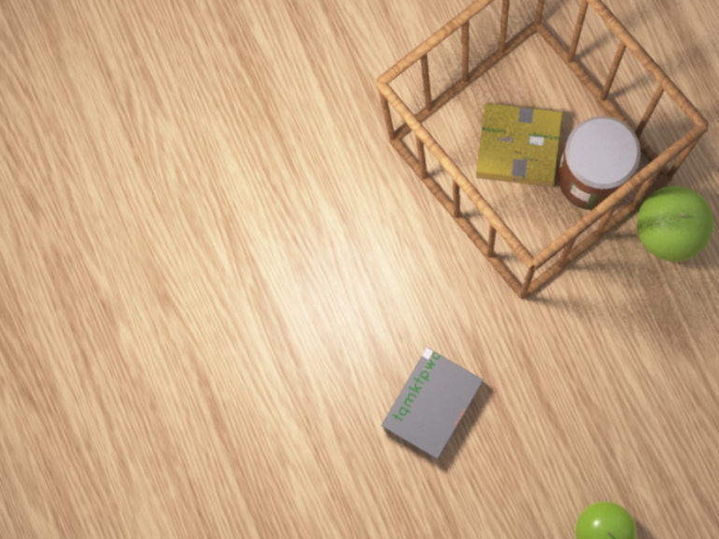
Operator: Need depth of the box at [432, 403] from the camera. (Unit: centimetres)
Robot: 122.9 cm or so.
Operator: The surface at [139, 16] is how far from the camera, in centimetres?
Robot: I'd estimate 135.5 cm.
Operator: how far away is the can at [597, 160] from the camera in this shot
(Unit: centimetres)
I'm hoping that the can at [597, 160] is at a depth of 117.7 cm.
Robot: Close to 117.3 cm.
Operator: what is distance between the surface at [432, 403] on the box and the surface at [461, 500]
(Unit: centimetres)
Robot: 10.6 cm or so.
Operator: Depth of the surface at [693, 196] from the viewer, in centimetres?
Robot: 120.5 cm.
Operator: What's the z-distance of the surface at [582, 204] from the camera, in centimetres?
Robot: It's about 125.6 cm away.
